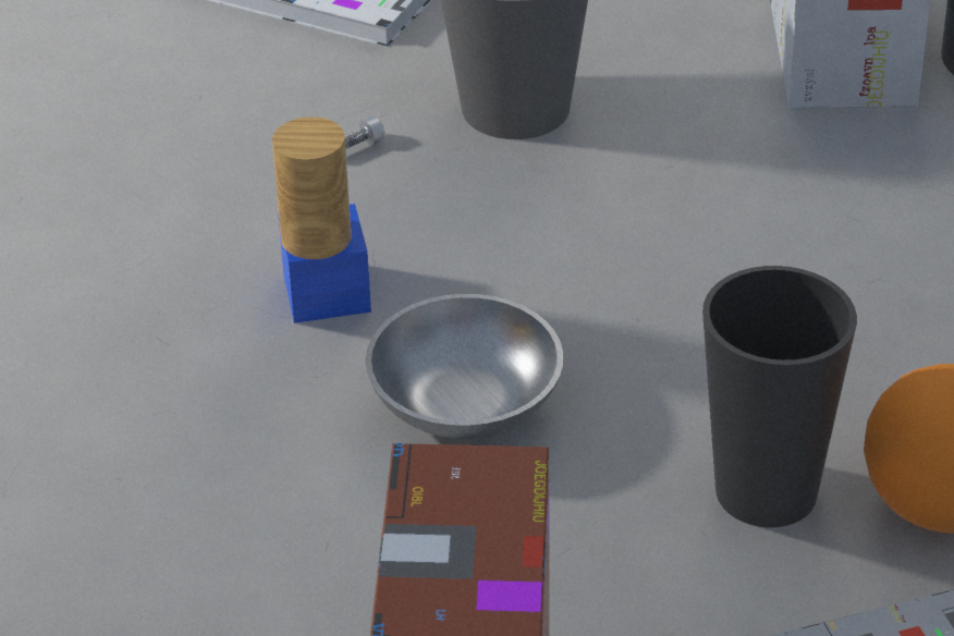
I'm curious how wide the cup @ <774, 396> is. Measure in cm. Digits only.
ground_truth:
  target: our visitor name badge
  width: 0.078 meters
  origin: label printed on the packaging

5.9

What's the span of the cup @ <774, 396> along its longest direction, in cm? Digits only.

12.2

